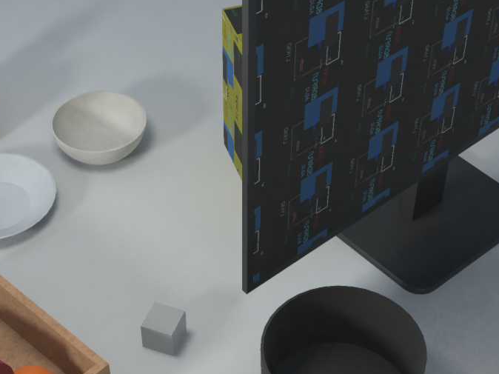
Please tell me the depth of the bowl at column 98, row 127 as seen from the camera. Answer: 1.54 m
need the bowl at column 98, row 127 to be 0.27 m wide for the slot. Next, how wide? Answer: 0.12 m
